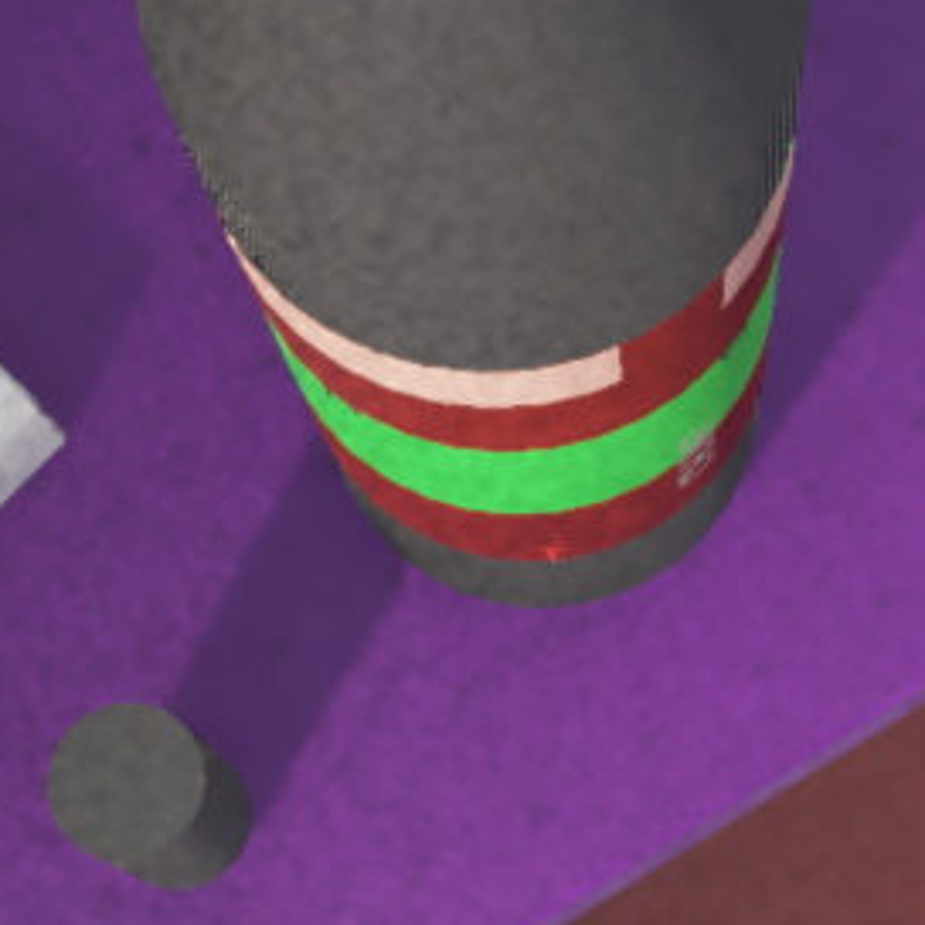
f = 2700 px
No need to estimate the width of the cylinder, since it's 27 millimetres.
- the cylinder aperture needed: 27 millimetres
